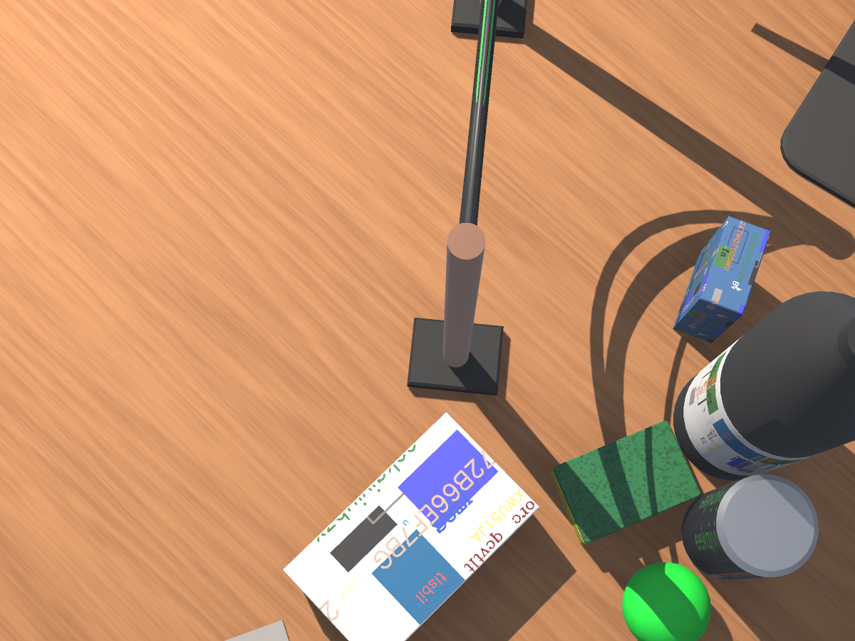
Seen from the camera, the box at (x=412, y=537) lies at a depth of 84.6 cm.
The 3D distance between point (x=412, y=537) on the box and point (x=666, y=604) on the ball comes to 17.9 cm.
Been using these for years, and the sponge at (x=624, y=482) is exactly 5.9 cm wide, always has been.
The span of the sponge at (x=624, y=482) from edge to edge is 5.9 cm.
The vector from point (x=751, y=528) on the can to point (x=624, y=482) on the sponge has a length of 11.9 cm.
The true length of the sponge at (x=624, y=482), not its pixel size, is 9.4 cm.
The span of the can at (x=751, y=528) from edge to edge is 6.4 cm.
